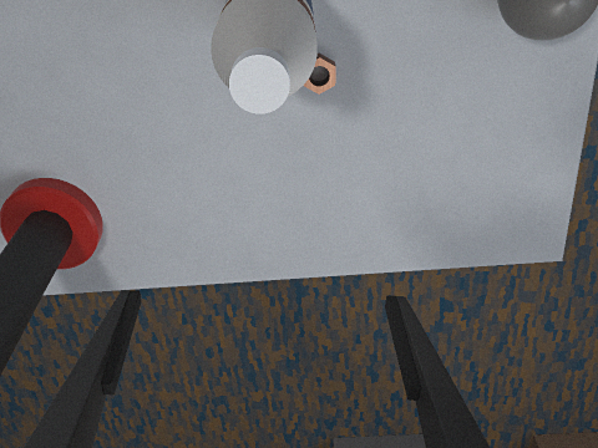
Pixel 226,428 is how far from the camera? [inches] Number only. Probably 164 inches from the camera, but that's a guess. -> 78
